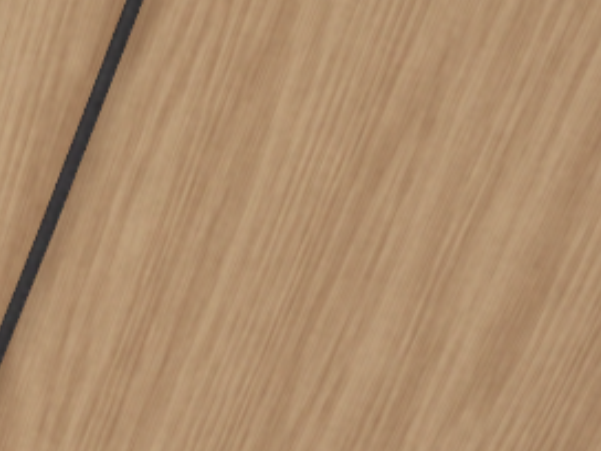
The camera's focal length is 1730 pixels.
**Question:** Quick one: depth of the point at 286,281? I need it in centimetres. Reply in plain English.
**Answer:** Looks like 53.3 centimeters.

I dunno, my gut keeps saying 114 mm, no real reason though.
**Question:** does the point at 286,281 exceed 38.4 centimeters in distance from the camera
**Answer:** yep

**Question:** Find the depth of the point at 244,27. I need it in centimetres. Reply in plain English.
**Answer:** It's about 49.5 centimeters away.

